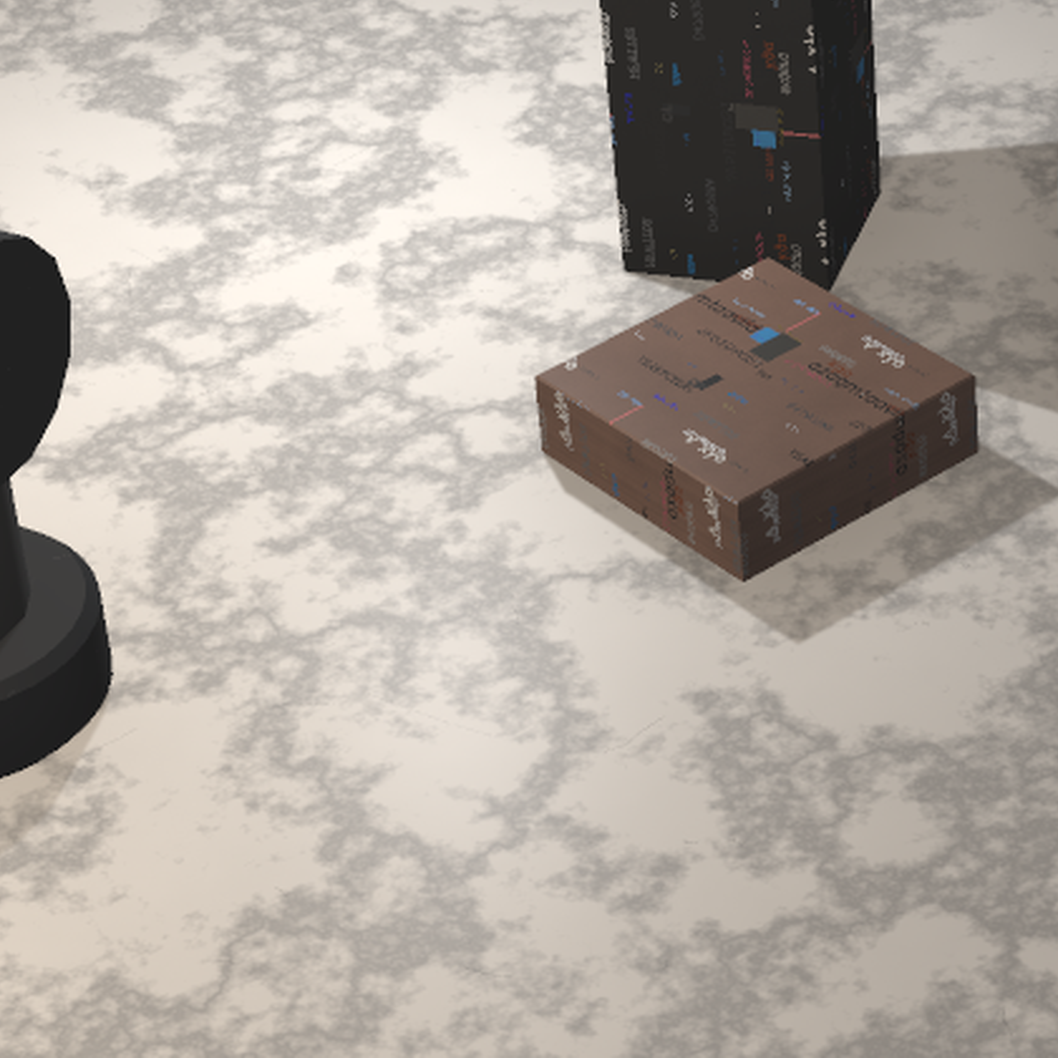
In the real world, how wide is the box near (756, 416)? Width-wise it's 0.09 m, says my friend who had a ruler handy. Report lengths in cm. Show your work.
Physical size ≈ 9.0 cm (as stated)
There's nothing to calculate: the width is 9.0 cm.
